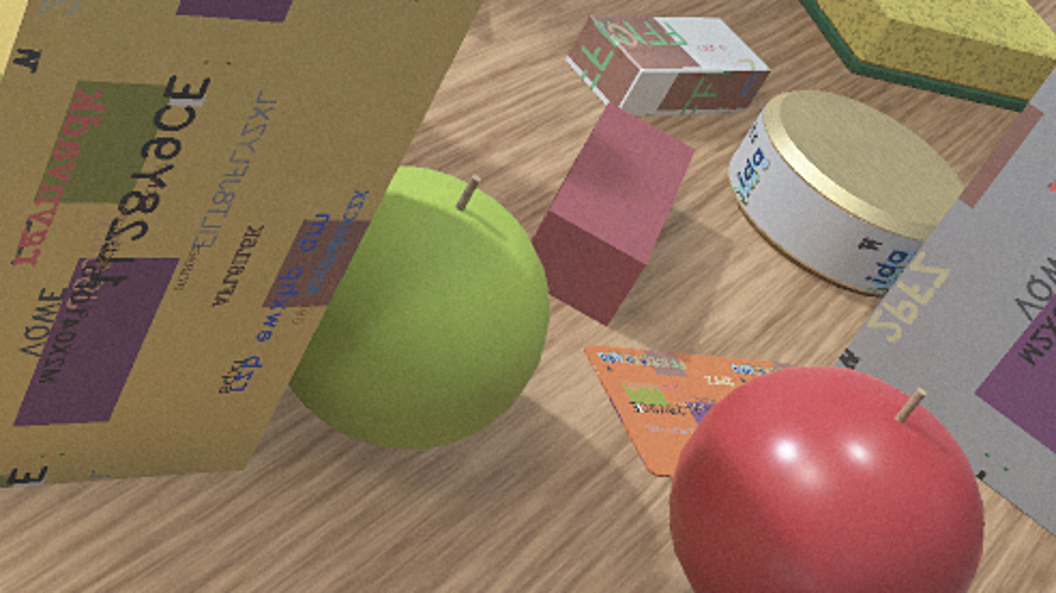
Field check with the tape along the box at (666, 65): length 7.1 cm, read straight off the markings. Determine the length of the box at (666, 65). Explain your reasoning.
Actual size = 7.1 cm, as given
So the length is 7.1 cm.
